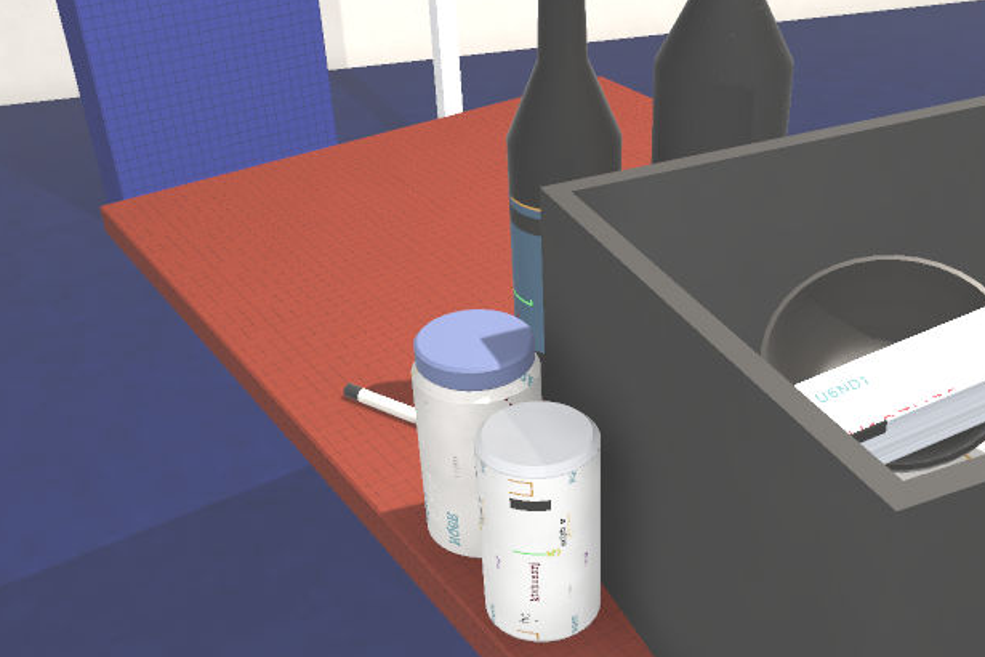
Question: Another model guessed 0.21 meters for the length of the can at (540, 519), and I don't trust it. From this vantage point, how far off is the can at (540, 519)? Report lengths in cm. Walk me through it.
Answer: Real span ≈ 13.2 cm
Endpoints: (537, 401), (537, 640)
Span in the image = 640 − 401 = 239 px
Focal length ≈ 1180 px
Distance from the camera = focal length × real span / span in the image = 1180 × 13.2 / 239 = 65.2 cm
